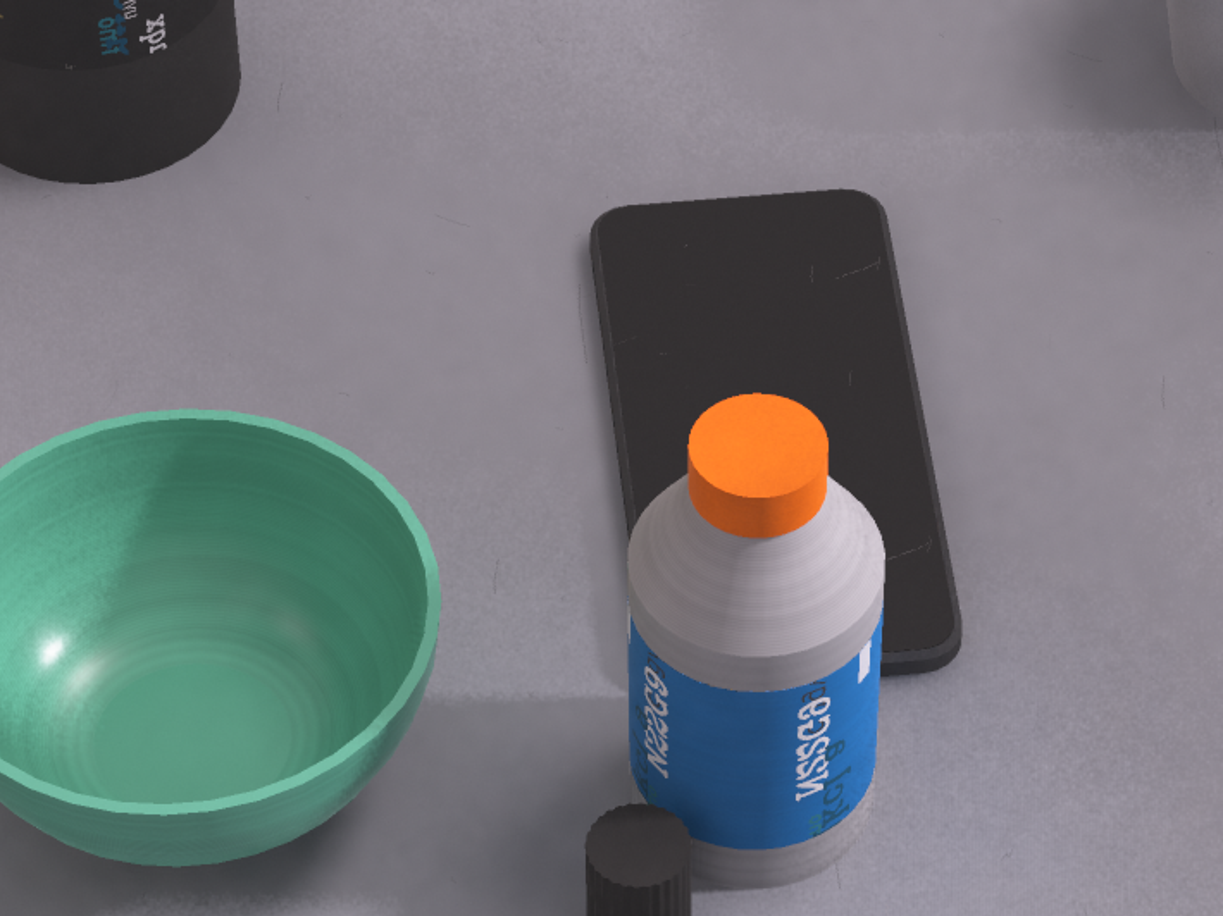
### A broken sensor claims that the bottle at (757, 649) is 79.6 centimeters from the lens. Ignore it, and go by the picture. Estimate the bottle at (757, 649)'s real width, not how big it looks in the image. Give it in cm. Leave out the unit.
5.5

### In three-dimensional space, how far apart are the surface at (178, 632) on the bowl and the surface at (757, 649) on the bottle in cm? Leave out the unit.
17.3

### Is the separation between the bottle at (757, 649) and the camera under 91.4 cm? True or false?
false

